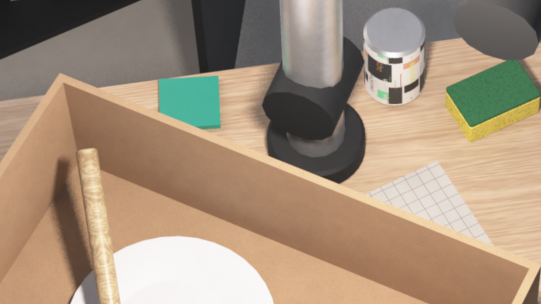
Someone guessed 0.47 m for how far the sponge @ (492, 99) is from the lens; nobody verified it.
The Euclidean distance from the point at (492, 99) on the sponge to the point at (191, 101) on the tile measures 0.37 m.
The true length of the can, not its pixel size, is 0.13 m.
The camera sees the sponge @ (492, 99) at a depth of 2.86 m.
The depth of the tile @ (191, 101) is 2.9 m.
